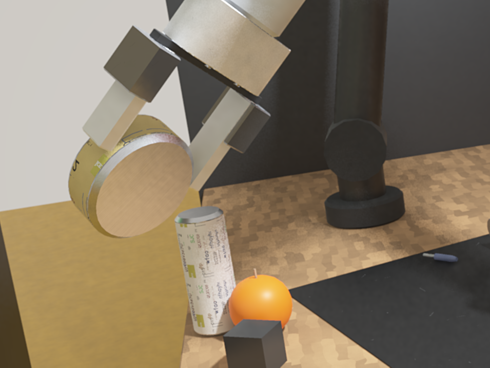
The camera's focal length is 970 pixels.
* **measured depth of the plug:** 116.5 centimetres.
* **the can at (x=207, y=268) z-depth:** 102.6 centimetres.
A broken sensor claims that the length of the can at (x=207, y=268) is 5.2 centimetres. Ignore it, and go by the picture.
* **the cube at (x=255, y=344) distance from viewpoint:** 91.5 centimetres.
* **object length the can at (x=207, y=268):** 13.9 centimetres.
